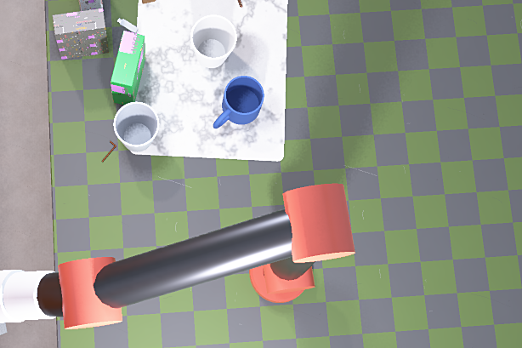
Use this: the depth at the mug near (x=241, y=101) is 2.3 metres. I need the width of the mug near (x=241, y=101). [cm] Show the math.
Distance from the camera = 230.0 cm (given)
Edges: (223, 99), (258, 111)
Span in the image = √((258 - 223)² + (111 - 99)²) = 37 px
Focal length ≈ 1300 px
Physical span = distance from the camera · span in the image / focal length = 230.0 · 37 / 1300 = 6.5 cm
